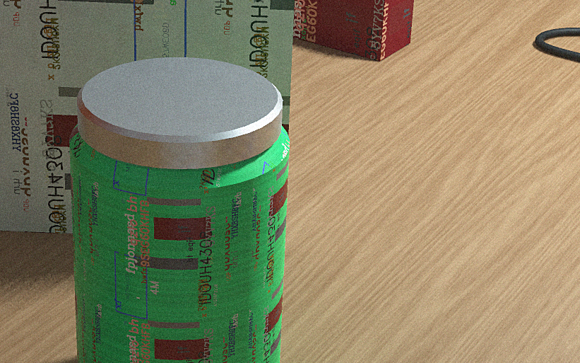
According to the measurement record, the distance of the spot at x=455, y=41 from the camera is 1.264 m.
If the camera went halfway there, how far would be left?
0.632 m

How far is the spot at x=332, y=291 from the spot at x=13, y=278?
Approx. 0.198 m

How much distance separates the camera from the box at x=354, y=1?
Approx. 1.205 m

